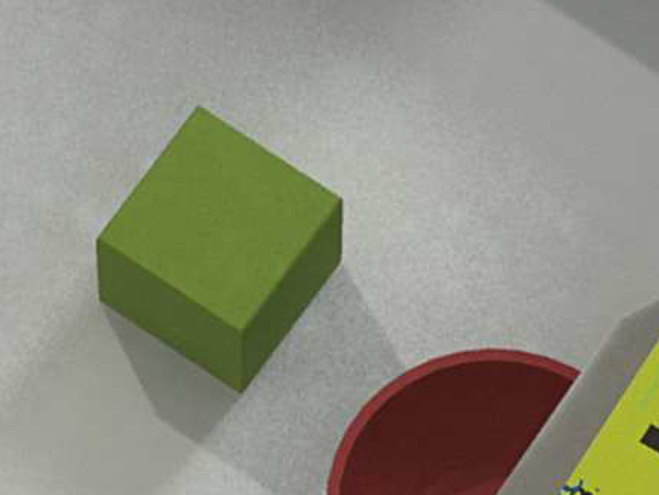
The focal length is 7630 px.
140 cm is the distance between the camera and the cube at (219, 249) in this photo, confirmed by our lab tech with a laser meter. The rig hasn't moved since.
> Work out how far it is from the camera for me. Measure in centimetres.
140
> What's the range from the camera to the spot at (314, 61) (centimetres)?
145
